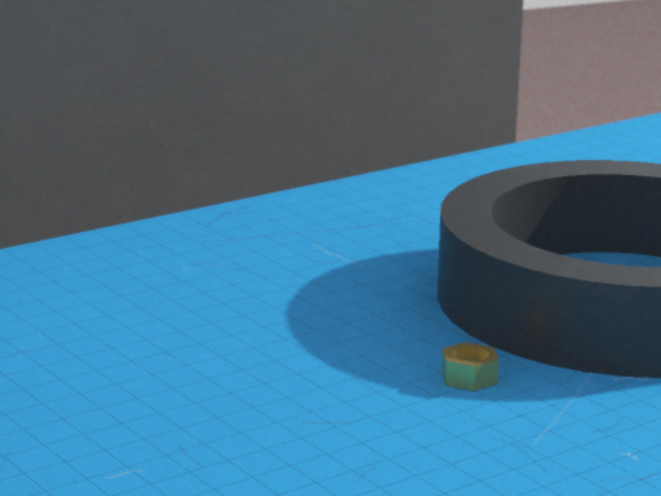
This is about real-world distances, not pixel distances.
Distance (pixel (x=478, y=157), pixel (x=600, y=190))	9.8 cm
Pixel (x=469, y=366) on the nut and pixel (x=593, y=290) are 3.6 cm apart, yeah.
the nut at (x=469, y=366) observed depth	42.1 cm
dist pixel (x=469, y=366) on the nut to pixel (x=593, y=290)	3.6 cm
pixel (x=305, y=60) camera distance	68.1 cm
